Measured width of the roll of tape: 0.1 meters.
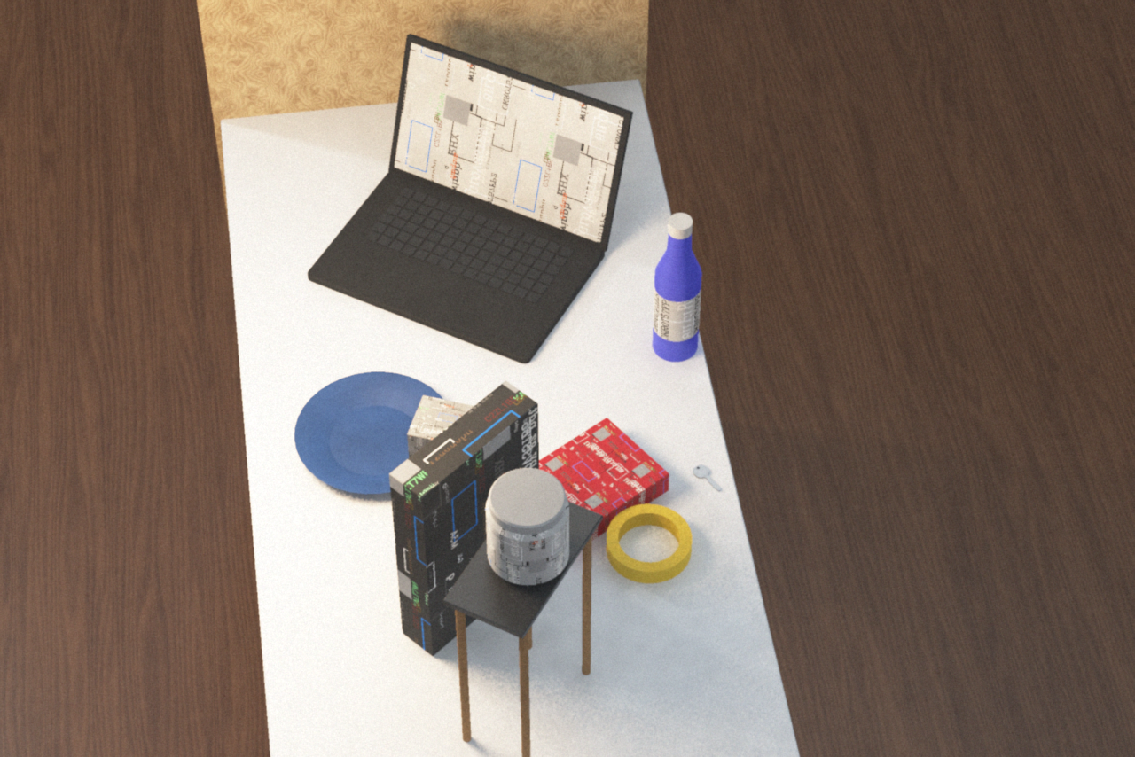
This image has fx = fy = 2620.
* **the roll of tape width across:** 0.1 meters.
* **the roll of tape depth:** 3.08 meters.
